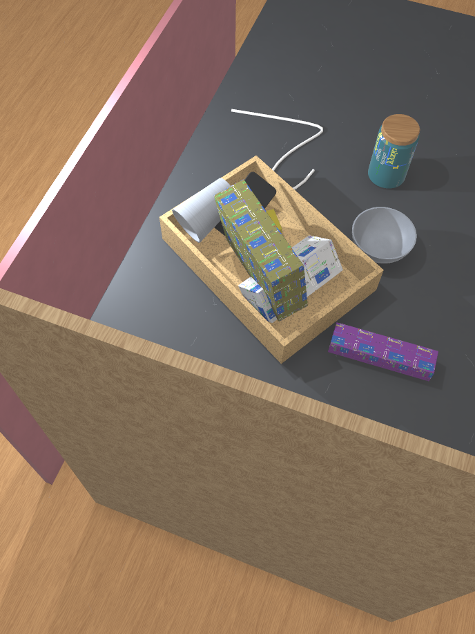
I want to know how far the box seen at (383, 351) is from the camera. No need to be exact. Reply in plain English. The range from the camera to the box seen at (383, 351) is 1.3 metres.
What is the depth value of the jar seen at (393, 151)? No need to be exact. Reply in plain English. Measured from the camera, the jar seen at (393, 151) is 1.4 metres away.
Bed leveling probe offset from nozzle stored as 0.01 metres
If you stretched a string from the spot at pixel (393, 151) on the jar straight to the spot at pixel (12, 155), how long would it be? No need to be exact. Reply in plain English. Measured in 3D, the distance from the spot at pixel (393, 151) on the jar to the spot at pixel (12, 155) is 1.6 metres.
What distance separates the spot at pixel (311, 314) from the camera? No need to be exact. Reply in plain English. In camera coordinates, the spot at pixel (311, 314) has a depth of 1.3 metres.
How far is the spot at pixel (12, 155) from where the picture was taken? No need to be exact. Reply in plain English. The distance from the camera to the spot at pixel (12, 155) is 2.4 metres.
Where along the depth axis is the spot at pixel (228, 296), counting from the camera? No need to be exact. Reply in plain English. Relative to the camera, the spot at pixel (228, 296) sits at a depth of 1.3 metres.
